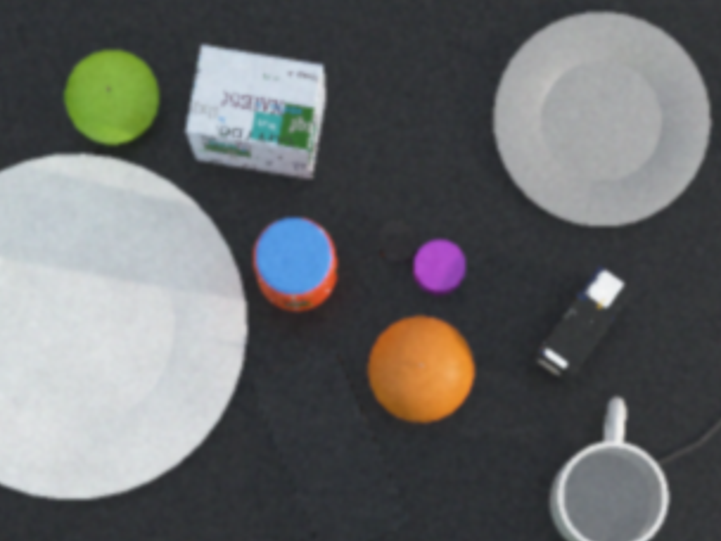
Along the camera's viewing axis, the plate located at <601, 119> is 2.7 m out.
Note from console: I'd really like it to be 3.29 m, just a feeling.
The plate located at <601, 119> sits 2.7 m from the camera.
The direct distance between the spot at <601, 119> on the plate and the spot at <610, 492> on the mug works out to 0.29 m.
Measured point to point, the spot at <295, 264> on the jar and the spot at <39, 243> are 0.24 m apart.
